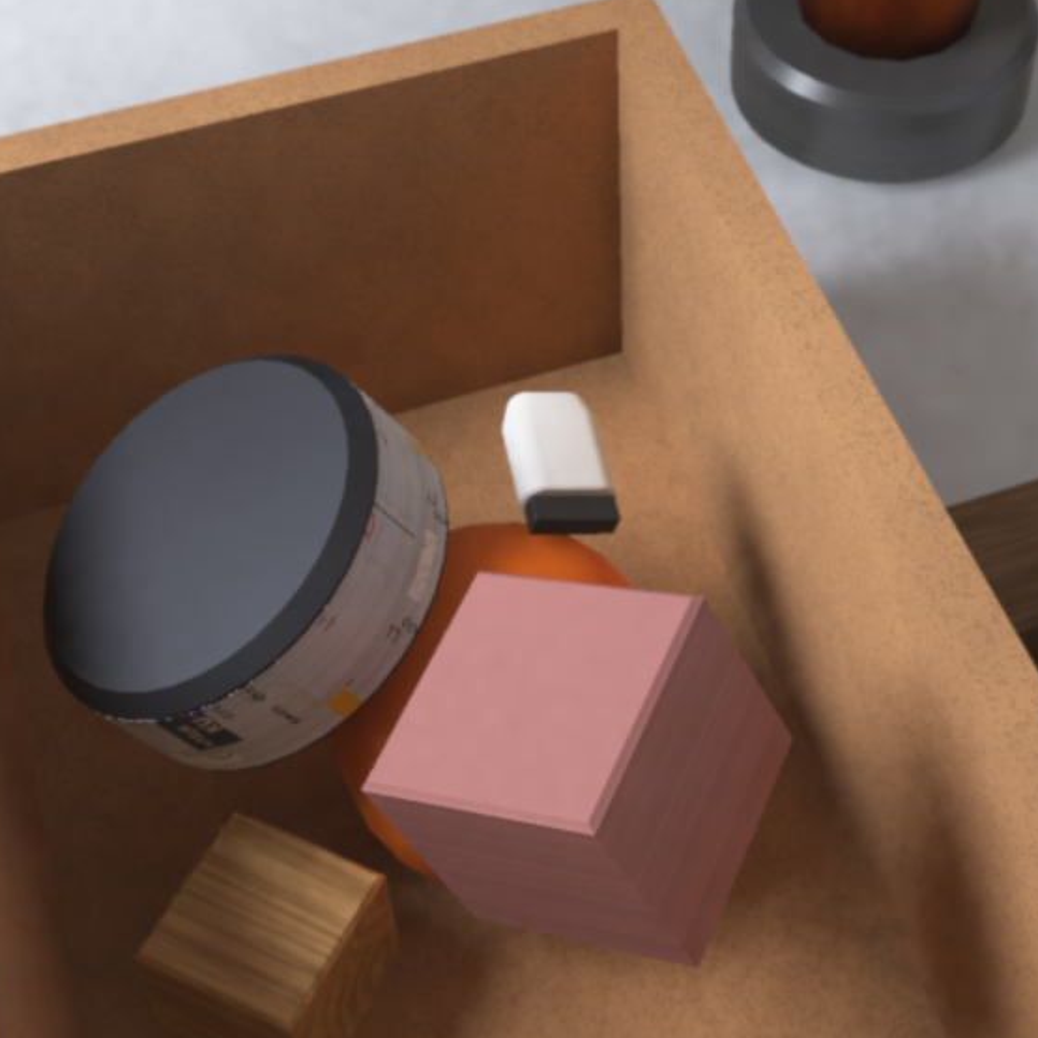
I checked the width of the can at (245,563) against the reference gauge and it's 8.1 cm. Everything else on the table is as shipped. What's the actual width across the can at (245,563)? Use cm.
8.1 cm.
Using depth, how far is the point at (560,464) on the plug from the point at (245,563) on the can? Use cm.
7.6 cm.
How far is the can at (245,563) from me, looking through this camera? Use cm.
41.2 cm.
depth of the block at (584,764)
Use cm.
35.2 cm.
